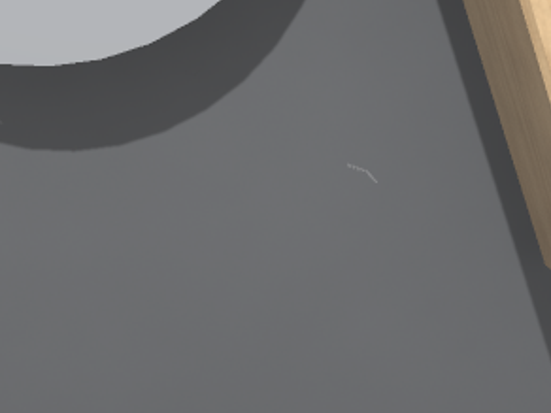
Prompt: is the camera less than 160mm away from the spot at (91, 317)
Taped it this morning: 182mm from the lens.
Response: No.

